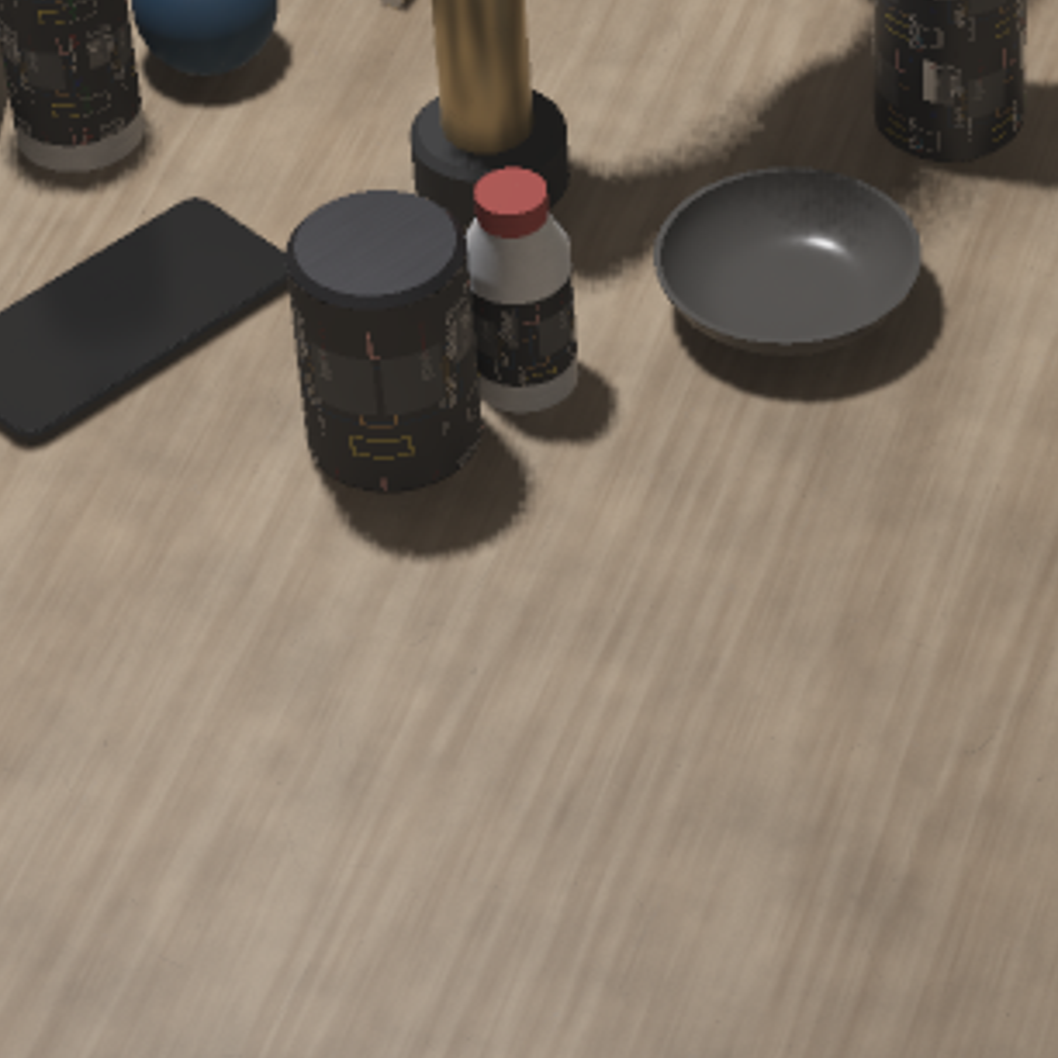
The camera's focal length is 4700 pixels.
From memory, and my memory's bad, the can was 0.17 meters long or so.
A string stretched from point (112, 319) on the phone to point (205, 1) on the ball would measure 0.17 meters.
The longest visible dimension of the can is 0.13 meters.
